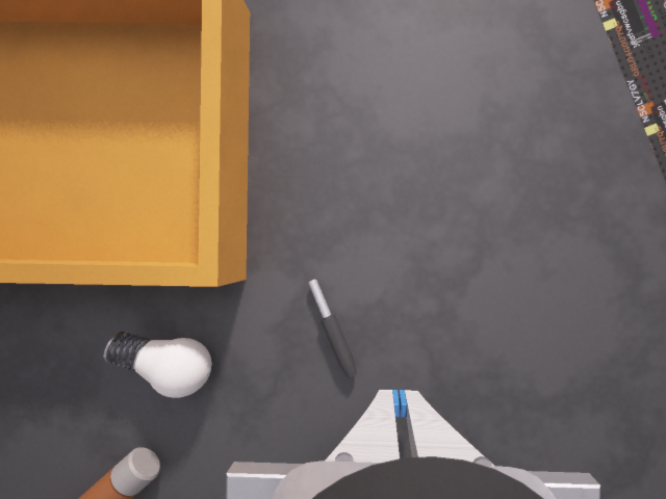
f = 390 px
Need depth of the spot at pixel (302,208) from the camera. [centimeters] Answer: approx. 18 centimetres
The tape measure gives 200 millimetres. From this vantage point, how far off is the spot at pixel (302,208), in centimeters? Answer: 20 centimetres
